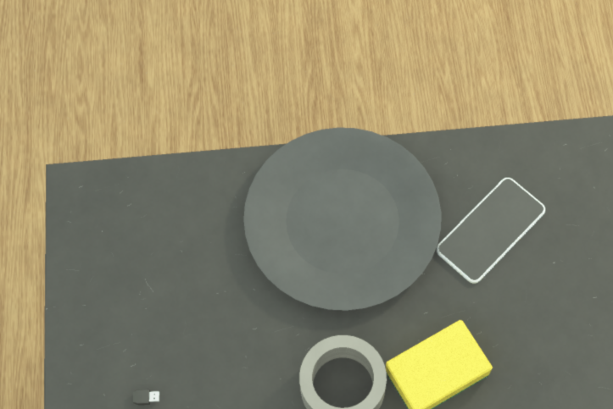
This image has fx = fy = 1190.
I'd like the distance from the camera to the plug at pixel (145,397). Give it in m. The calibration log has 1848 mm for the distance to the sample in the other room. Looks like 1.5 m.
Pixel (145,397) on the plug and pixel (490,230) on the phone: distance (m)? About 0.5 m apart.
